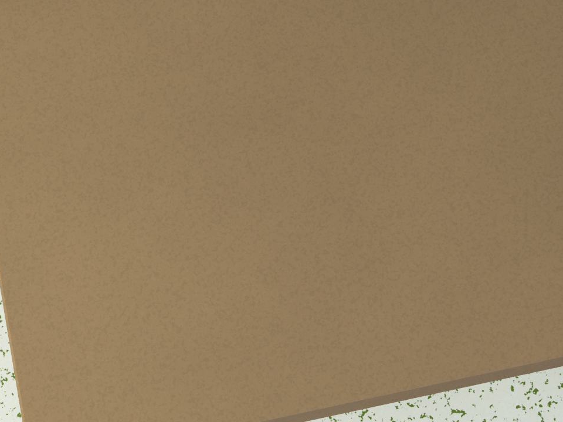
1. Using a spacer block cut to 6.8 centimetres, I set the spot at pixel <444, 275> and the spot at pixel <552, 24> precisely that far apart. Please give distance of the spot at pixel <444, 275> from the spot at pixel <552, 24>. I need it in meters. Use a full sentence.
The segment joining the spot at pixel <444, 275> and the spot at pixel <552, 24> has a length of 0.068m.
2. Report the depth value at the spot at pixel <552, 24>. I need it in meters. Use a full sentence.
The distance from the camera to the spot at pixel <552, 24> is 0.348m.
